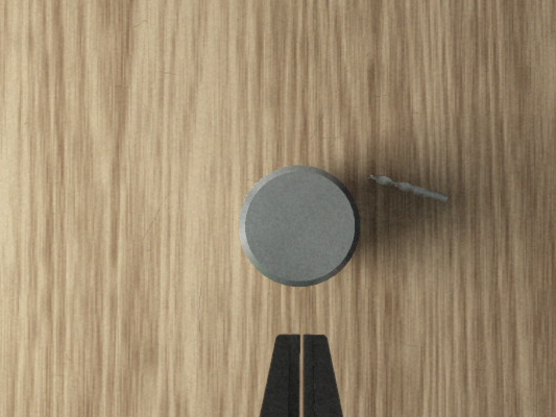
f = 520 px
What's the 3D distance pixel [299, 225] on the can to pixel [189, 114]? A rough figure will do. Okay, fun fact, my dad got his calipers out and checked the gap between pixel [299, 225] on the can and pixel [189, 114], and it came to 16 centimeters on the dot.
As the crow flies, pixel [299, 225] on the can to pixel [189, 114] is 16 centimeters.
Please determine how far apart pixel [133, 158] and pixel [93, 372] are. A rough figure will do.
In the real scene, pixel [133, 158] and pixel [93, 372] are separated by 17 centimeters, point to point.
